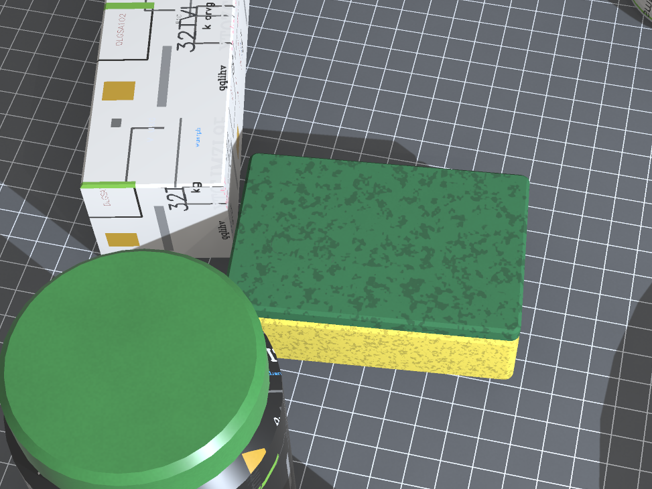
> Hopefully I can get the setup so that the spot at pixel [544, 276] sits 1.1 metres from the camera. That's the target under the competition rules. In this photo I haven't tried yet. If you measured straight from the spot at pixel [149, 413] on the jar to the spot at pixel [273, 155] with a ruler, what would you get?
0.139 metres.
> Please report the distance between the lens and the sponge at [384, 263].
0.401 metres.
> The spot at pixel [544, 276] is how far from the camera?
0.433 metres.
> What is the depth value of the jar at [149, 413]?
0.304 metres.
